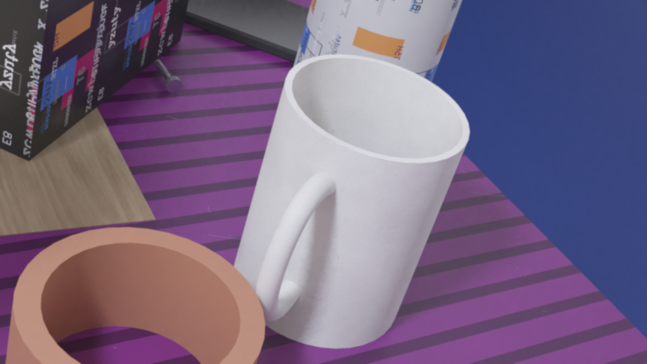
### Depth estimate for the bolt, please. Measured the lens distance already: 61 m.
It looks closer to 61 centimeters, so I'd double-check that 61 m.

